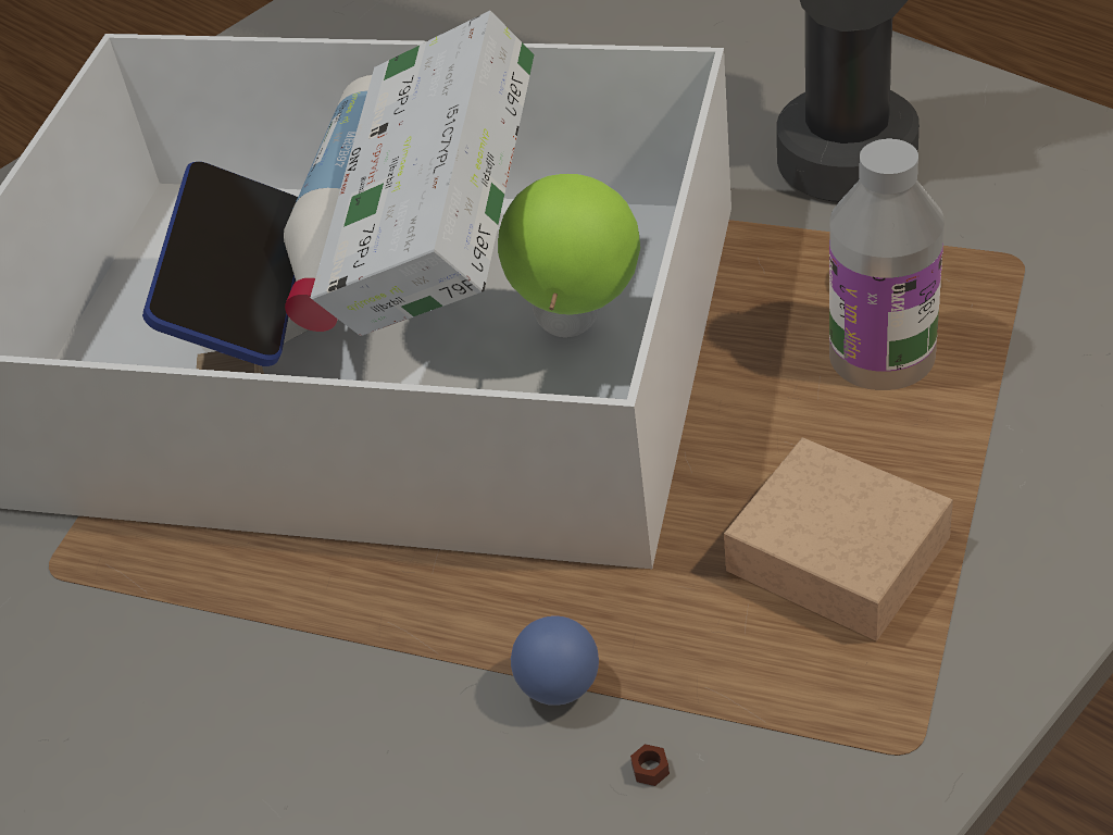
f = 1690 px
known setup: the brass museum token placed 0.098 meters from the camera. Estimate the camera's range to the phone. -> ~0.958 meters
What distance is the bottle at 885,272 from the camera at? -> ~0.892 meters
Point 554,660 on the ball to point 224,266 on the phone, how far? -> ~0.317 meters
